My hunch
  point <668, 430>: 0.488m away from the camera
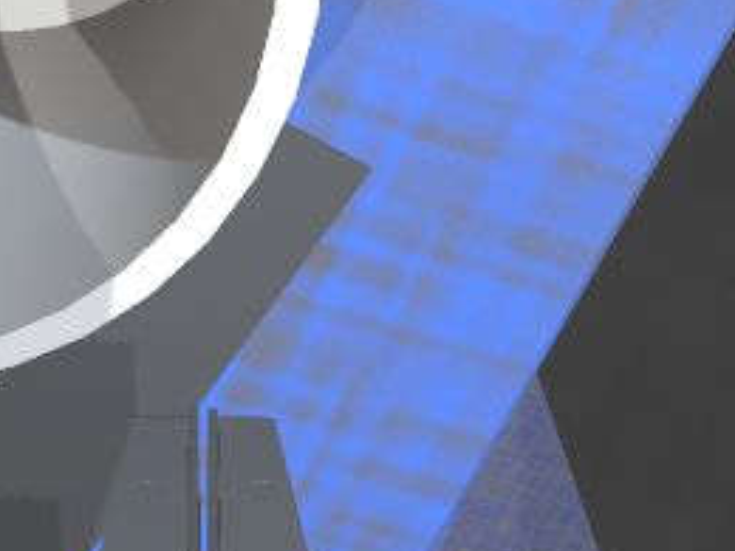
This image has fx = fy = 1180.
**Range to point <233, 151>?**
around 0.086m

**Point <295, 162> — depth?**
around 0.176m

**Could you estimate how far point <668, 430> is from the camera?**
around 0.794m

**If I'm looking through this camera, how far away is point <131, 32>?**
around 0.143m

